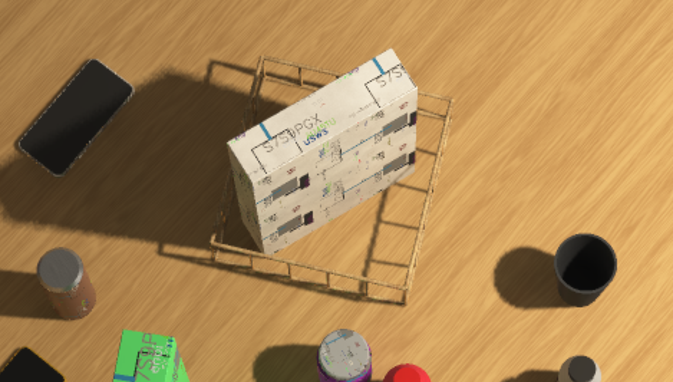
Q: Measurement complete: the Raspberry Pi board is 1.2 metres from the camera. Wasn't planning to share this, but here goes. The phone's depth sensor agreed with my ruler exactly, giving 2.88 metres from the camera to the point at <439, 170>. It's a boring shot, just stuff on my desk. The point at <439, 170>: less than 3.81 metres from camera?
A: Yes.
